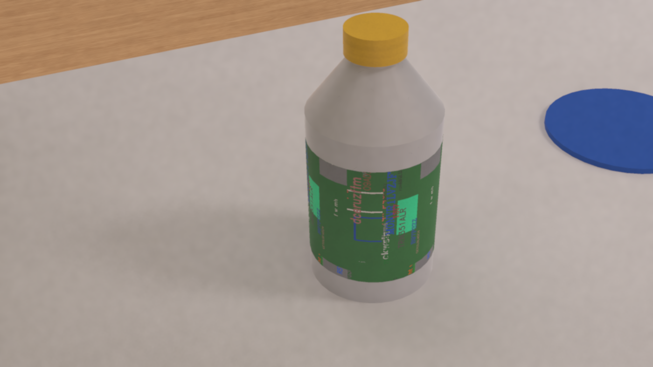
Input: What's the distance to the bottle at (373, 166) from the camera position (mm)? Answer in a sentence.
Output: Its depth is about 357 mm.
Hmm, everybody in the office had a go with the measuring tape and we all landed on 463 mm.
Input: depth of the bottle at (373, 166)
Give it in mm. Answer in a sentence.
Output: It's 463 mm.
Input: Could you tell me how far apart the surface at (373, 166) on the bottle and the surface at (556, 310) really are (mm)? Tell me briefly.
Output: 169 mm
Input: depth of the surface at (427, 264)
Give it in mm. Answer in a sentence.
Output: It's 537 mm away.
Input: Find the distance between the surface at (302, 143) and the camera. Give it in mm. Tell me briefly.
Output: 693 mm.
